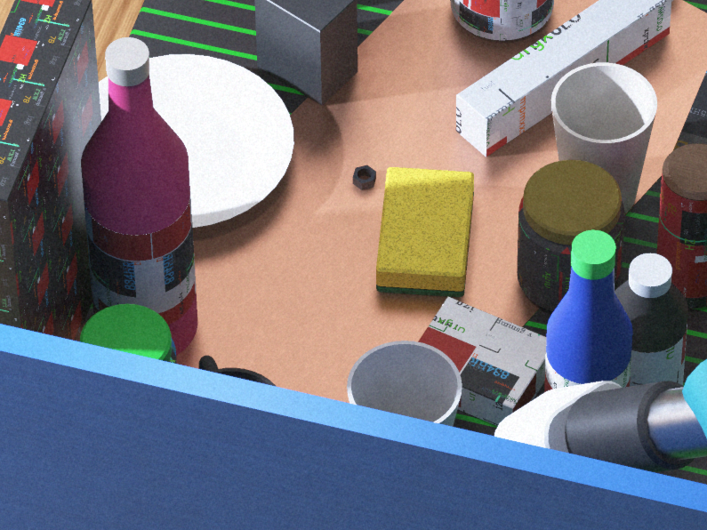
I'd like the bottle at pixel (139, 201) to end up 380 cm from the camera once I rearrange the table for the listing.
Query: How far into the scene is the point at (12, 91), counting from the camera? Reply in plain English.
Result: 327 cm, roughly.
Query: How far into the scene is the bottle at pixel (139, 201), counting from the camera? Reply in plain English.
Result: Looks like 333 cm.
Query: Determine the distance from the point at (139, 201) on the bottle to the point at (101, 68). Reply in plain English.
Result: ~123 cm
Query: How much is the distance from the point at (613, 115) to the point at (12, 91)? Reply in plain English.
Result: About 51 cm, straight-line.
